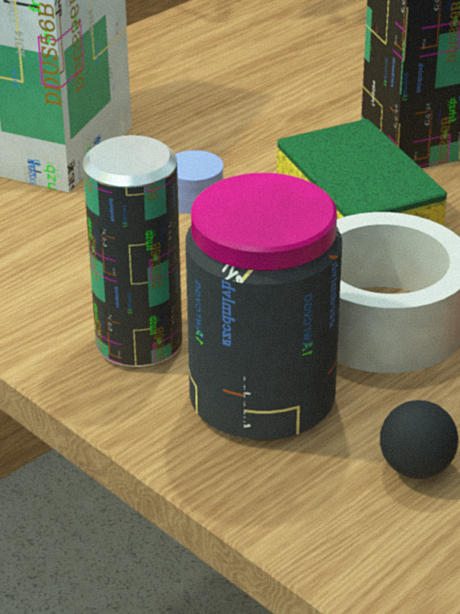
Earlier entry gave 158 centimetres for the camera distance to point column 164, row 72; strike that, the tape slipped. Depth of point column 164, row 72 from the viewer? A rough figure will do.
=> The camera is 123 centimetres from point column 164, row 72.
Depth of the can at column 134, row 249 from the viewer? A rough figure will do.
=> It's roughly 86 centimetres from the lens.
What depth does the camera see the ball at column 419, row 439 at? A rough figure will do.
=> Approximately 81 centimetres.
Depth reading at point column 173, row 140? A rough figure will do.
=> Looks like 114 centimetres.
